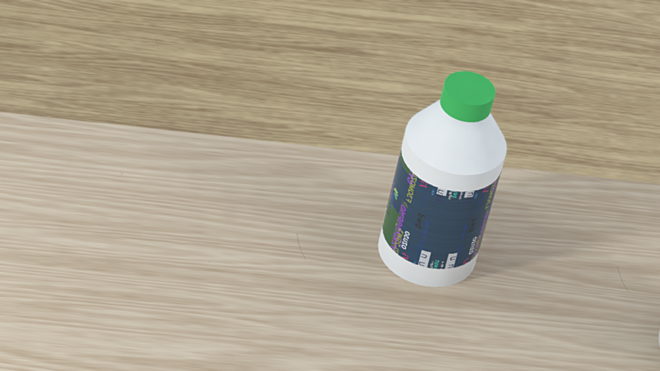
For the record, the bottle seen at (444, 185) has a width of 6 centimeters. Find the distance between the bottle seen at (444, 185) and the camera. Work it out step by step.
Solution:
Physical size = 6.0 cm, as given
Edges: (397, 165), (495, 191)
Apparent size = √((495 − 397)² + (191 − 165)²) = 101 px
Focal length ≈ 2560 px
Distance = focal length × physical size ÷ apparent size = 2560 × 6.0 ÷ 101 = 152.1 cm
